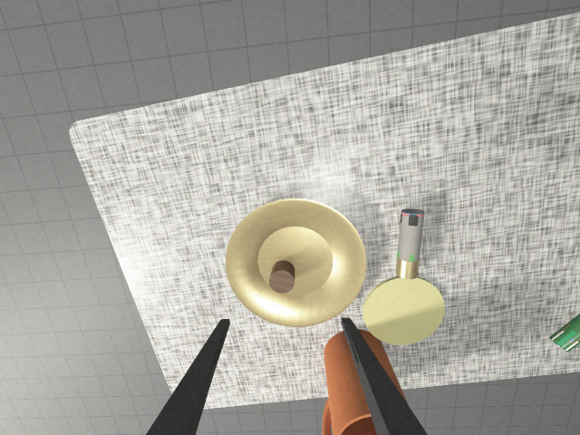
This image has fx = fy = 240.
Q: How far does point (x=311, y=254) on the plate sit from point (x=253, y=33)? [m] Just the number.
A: 0.216
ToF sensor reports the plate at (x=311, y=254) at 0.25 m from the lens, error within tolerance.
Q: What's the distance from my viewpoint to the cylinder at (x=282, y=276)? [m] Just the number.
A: 0.233
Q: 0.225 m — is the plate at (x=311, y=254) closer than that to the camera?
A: no
